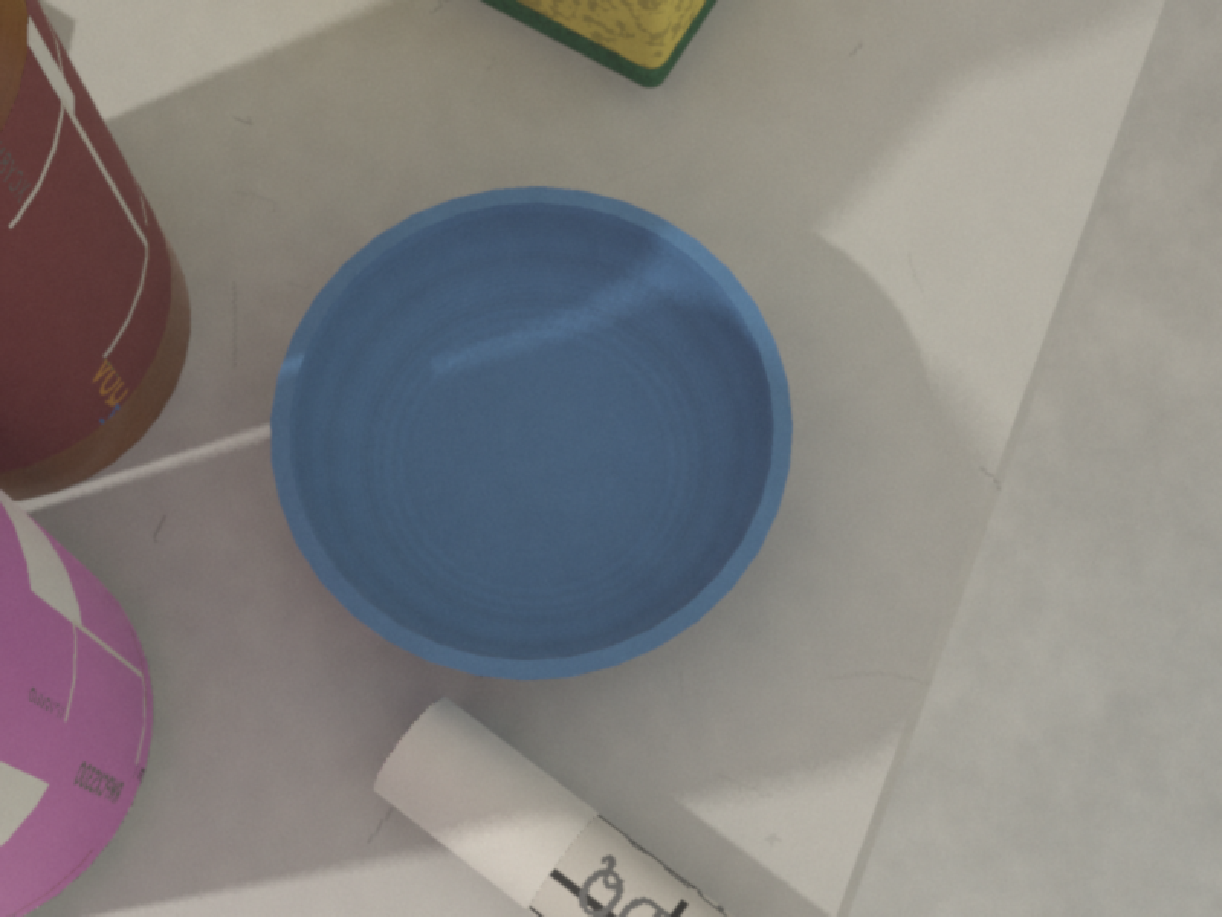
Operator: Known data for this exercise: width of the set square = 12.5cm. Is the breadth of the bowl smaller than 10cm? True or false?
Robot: True.
